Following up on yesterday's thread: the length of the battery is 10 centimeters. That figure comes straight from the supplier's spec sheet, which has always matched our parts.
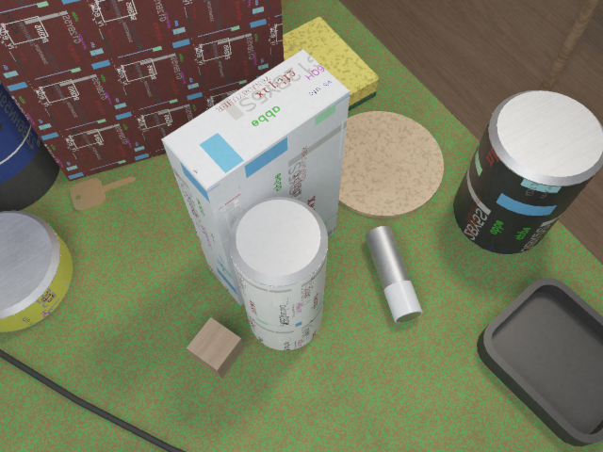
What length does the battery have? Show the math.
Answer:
True size ≈ 10.0 cm (as stated)
There's nothing to calculate: the length is 10.0 cm.
